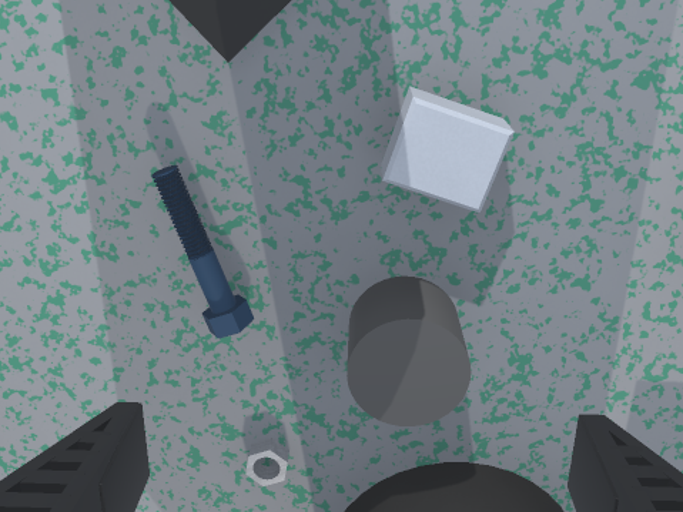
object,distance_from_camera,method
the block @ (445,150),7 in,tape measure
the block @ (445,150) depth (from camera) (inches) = 7
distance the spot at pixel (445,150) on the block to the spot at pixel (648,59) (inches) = 2
